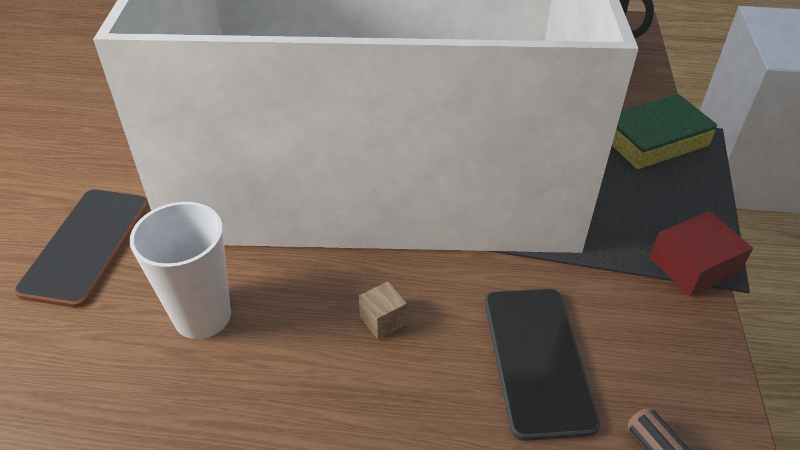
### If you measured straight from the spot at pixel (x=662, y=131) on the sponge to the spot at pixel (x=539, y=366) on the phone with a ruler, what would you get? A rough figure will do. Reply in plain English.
My estimate is 0.33 m.

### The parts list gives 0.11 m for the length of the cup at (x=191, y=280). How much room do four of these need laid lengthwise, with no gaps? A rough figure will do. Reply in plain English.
That comes to 0.44 m.

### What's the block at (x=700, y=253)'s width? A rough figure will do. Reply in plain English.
0.06 m wide.

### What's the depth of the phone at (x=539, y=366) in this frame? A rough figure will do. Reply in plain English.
0.55 m from the camera.

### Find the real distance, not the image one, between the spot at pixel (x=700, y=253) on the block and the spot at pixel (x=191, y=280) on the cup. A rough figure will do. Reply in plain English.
Straight line: 0.41 m.

